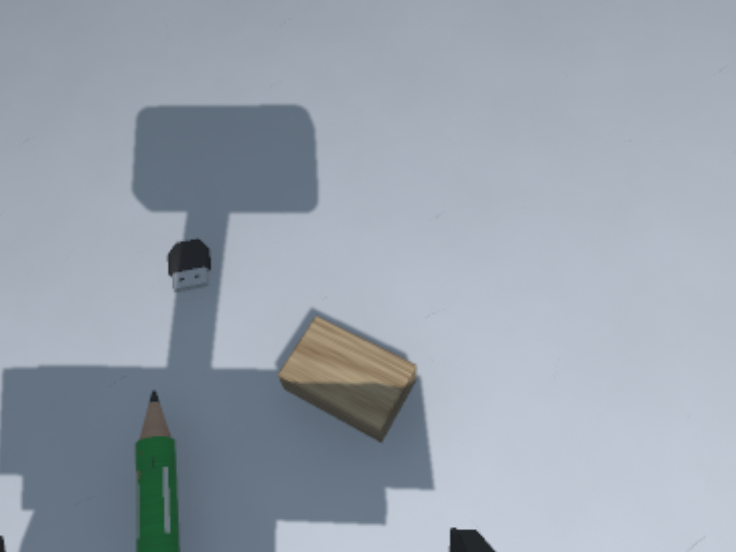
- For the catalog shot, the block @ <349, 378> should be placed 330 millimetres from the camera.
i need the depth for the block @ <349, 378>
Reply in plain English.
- Estimated at 277 millimetres.
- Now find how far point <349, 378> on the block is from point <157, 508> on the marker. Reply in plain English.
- Roughly 94 millimetres.
